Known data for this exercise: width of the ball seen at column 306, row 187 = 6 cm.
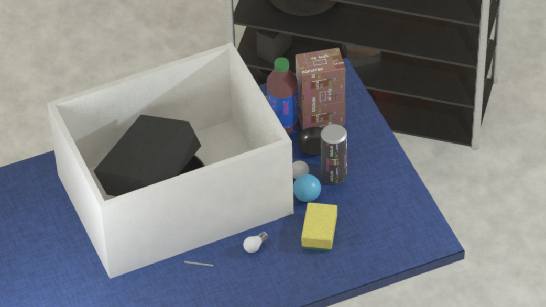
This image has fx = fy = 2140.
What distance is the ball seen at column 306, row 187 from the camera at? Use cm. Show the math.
Actual span = 6.0 cm (from the question)
Opposite edges: (293, 187), (320, 187)
Span in the image = 320 − 293 = 27 px
Distance = focal length × actual span ÷ span in the image = 2140 × 6.0 ÷ 27 = 475.6 cm
